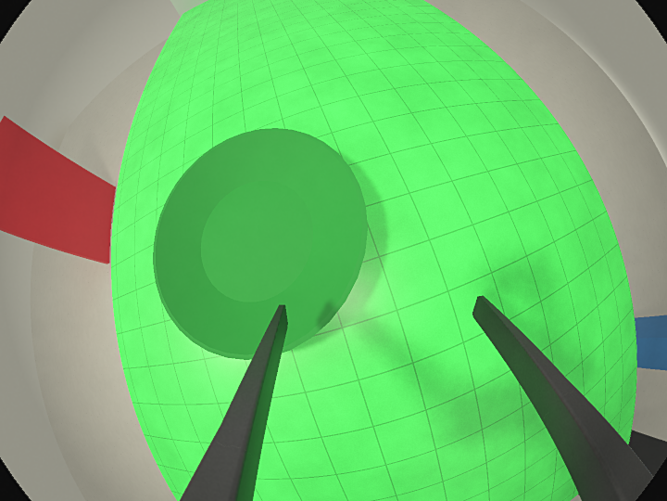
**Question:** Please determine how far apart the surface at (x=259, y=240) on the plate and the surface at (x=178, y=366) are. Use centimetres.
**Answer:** about 12.1 centimetres

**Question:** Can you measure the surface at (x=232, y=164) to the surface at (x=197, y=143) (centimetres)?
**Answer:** about 7.5 centimetres

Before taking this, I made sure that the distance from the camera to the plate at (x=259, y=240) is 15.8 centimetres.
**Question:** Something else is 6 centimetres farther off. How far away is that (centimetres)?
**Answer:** 21.8 centimetres

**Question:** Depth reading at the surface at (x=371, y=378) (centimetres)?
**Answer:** about 13.3 centimetres

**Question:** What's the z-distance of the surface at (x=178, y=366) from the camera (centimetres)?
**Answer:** about 14.8 centimetres

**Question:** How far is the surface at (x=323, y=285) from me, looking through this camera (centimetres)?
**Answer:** about 13.5 centimetres

